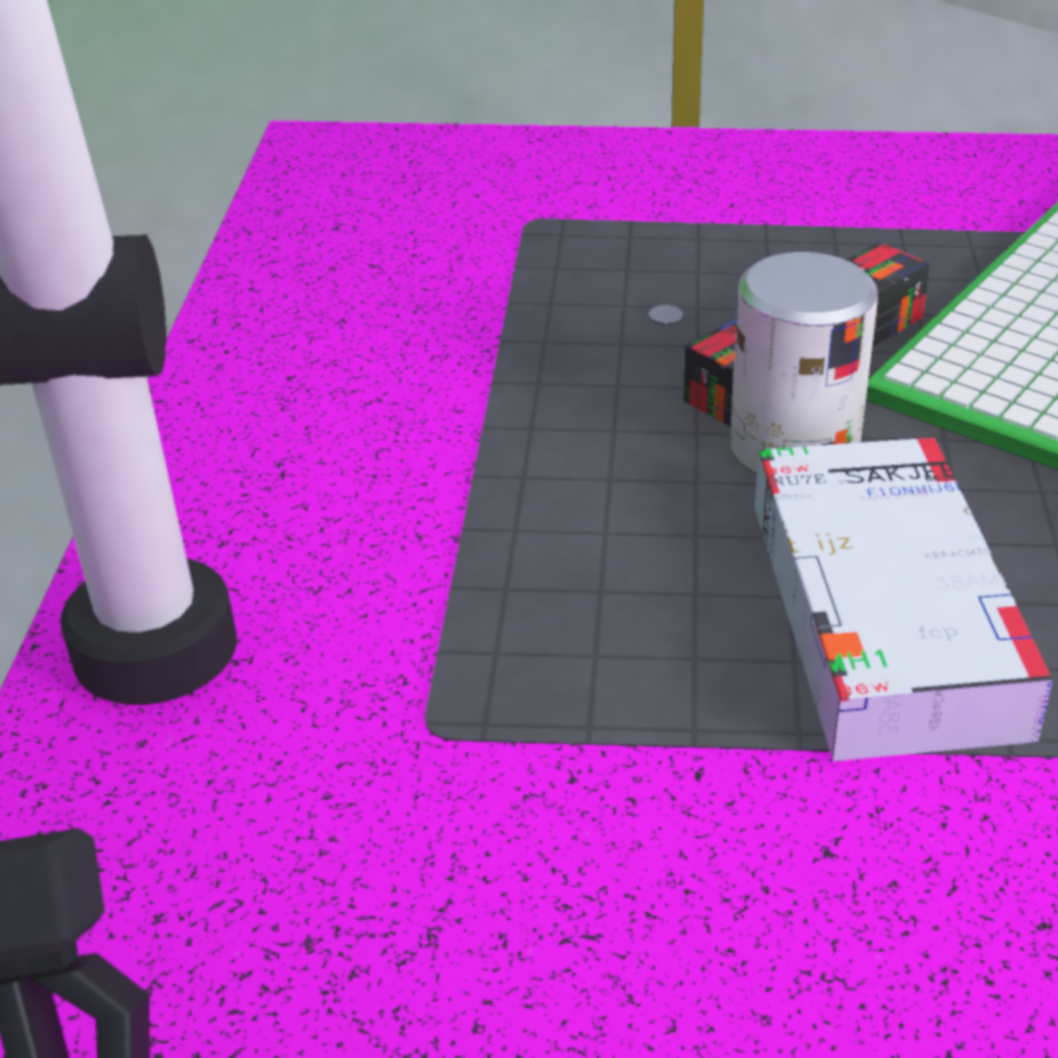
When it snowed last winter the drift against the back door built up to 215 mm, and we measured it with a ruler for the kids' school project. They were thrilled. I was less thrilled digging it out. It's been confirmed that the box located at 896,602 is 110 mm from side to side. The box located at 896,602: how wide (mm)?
110
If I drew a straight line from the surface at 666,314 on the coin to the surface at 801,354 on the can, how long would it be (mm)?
231
